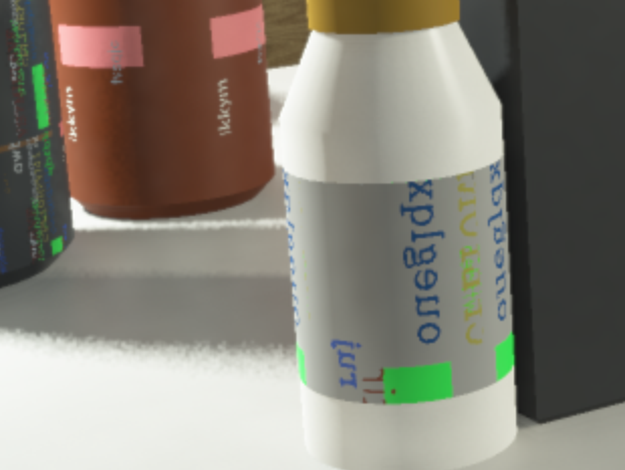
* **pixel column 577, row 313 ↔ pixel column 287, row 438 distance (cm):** 7
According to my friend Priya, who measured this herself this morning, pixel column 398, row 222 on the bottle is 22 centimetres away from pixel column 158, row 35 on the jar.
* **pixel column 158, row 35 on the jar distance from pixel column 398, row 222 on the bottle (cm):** 22
